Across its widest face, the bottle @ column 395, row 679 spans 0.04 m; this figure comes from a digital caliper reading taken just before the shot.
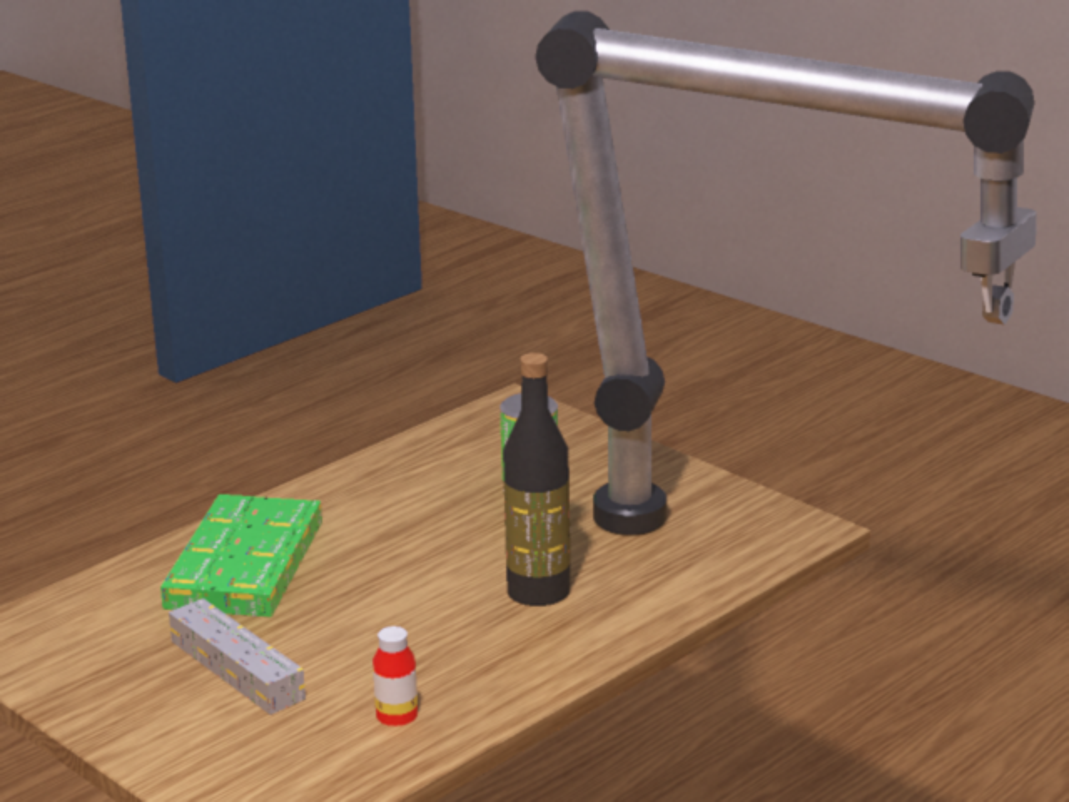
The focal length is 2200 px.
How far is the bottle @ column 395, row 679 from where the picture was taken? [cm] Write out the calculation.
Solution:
Physical size ≈ 4.0 cm (from the question)
Edges: (375, 677), (415, 675)
Apparent size = √((415 - 375)² + (677 - 675)²) = 40 px
Distance from the camera = focal length × physical size / apparent size = 2200 × 4.0 / 40 = 220.0 cm
